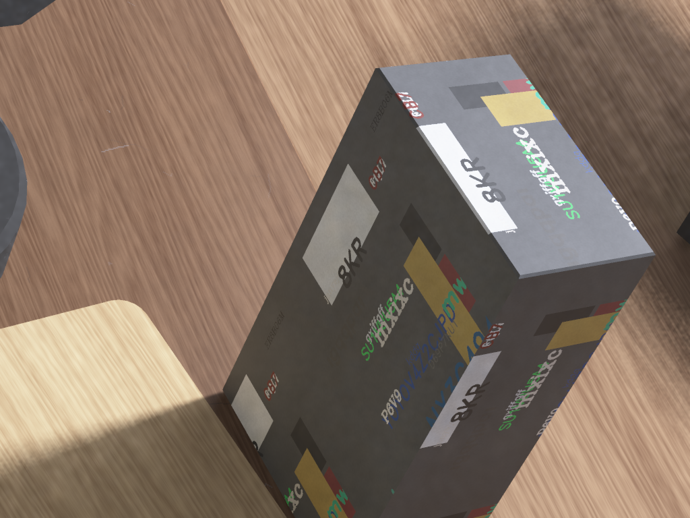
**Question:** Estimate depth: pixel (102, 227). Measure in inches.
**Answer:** approx. 35.2 inches

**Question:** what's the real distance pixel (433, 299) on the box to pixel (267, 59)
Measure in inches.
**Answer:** approx. 66.3 inches

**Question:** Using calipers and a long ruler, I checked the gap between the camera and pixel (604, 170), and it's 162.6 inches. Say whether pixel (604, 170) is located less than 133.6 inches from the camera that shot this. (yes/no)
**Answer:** no

